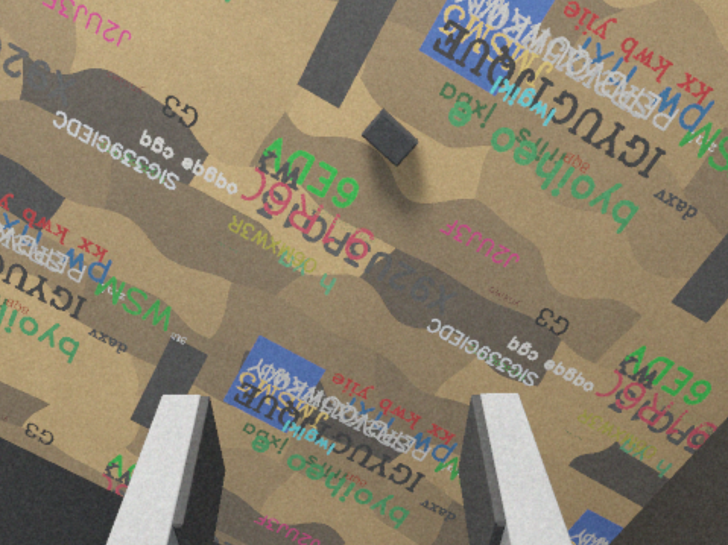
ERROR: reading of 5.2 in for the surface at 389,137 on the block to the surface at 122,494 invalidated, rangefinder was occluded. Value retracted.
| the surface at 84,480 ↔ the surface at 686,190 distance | 54.2 in |
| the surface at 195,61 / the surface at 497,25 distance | 7.1 in |
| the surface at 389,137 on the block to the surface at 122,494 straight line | 13.7 in |
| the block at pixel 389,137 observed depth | 15.3 in |
